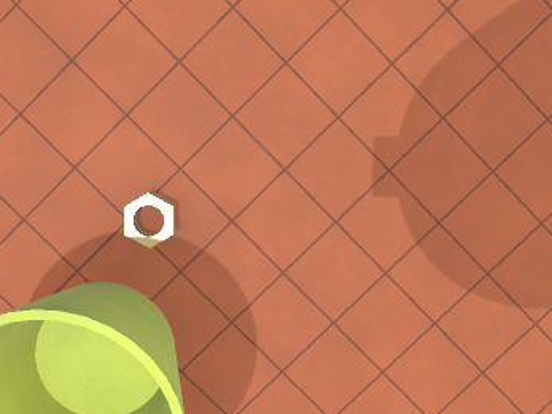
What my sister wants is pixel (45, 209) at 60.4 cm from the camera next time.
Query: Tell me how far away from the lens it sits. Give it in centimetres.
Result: 36.7 cm
